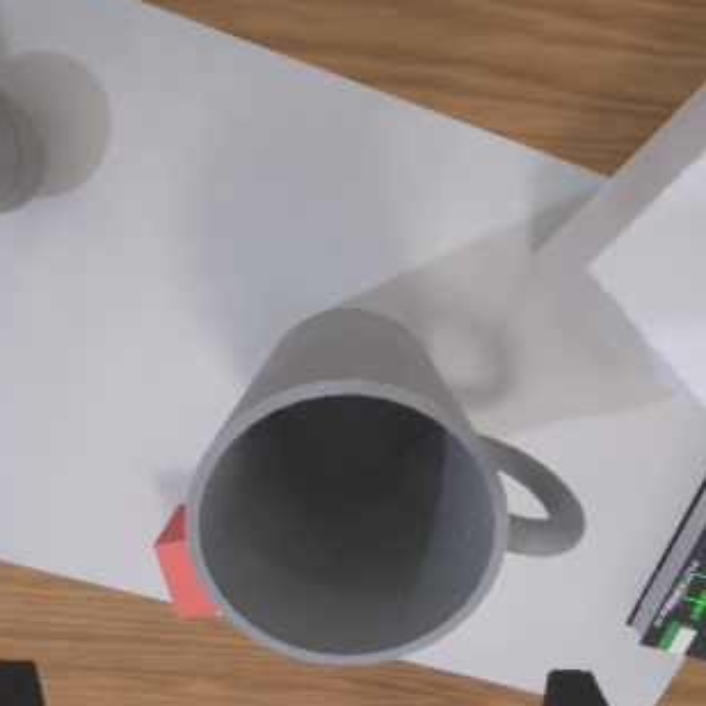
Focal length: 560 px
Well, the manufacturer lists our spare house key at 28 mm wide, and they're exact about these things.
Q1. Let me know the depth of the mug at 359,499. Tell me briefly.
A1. Its depth is about 205 mm.

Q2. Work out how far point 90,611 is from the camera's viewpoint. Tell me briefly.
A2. Point 90,611 sits about 244 mm away.

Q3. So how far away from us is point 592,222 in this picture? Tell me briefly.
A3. I'd estimate 186 mm.

